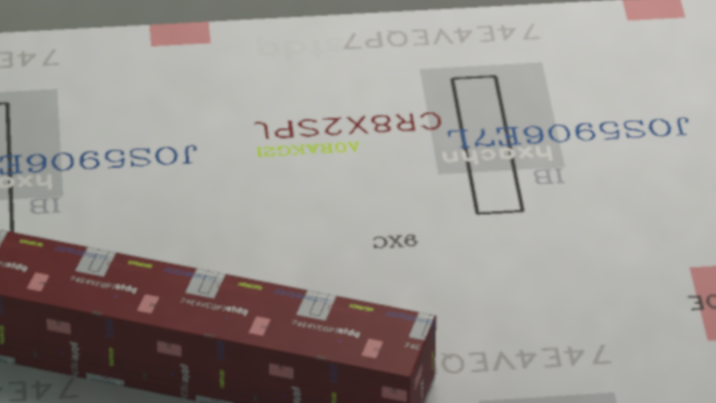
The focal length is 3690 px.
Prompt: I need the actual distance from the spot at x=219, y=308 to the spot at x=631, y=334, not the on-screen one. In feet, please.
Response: 0.7 ft.

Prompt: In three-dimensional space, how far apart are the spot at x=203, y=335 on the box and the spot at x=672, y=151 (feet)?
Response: 1 ft.

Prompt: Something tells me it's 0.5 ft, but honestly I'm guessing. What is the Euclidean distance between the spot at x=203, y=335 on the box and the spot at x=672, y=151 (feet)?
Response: 1 ft.

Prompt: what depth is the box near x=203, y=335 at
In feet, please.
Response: 5.6 ft.

